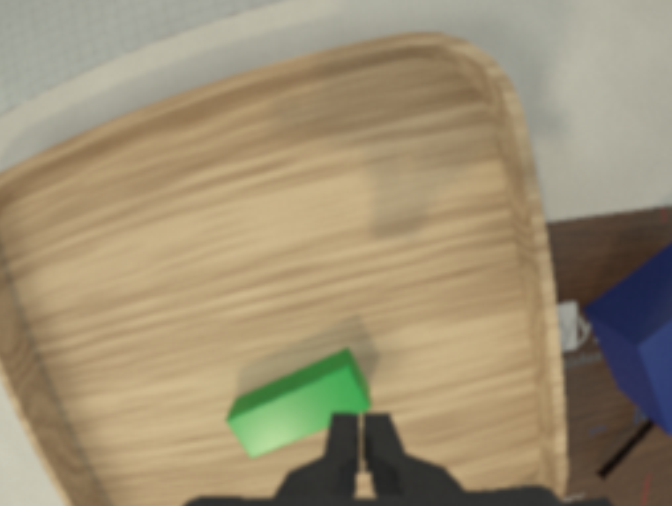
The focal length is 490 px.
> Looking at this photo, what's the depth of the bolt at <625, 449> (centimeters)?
21.2
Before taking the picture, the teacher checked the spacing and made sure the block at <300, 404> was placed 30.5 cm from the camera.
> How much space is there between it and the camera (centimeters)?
30.5
